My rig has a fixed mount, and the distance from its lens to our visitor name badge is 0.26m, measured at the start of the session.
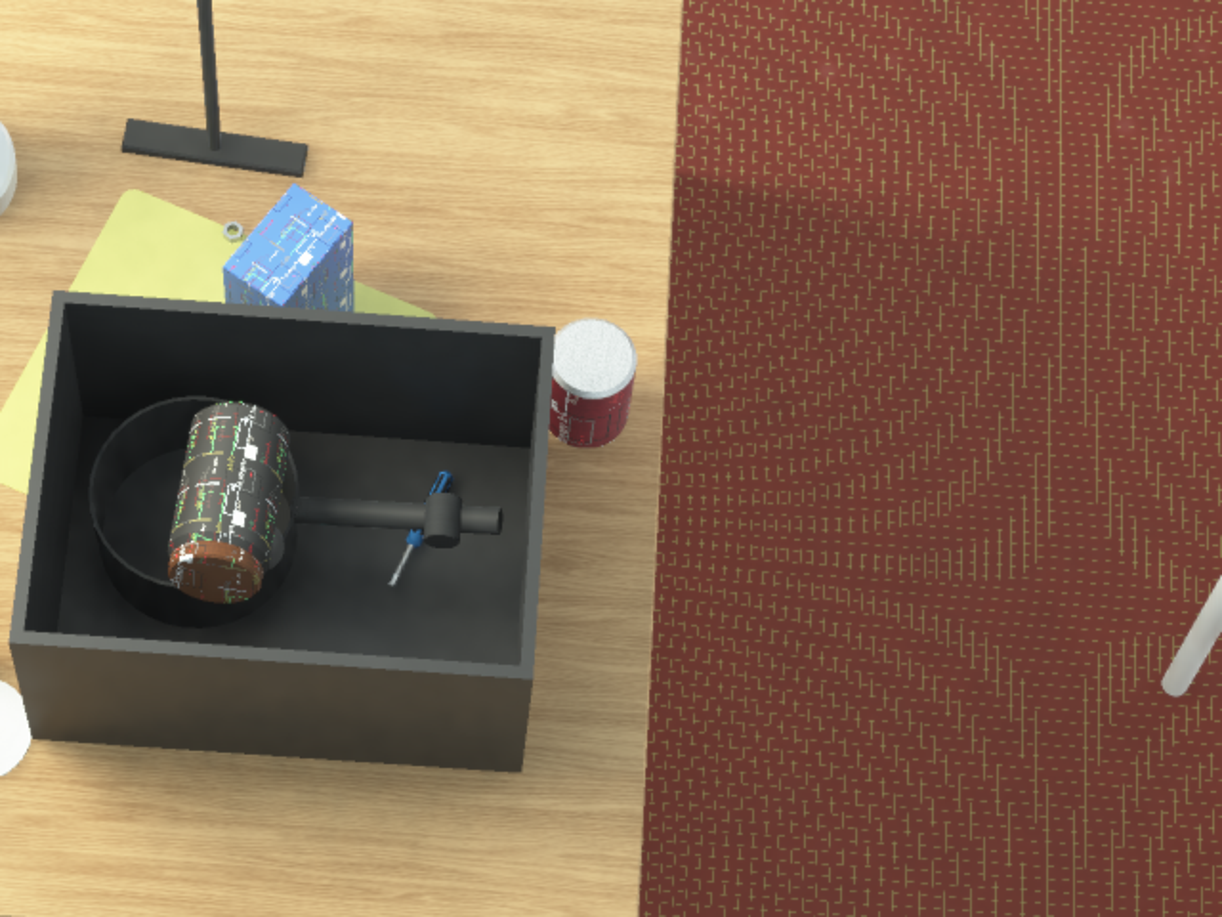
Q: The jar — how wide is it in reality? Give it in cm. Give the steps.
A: Depth ~ 289.2 cm
Edge pixels: (177, 493), (277, 511)
Size in pixels = sqrt((277 - 177)**2 + (511 - 493)**2) = 102 px
Focal length ~ 3700 px
Actual size = depth * size in pixels / focal length = 289.2 * 102 / 3700 = 8.0 cm
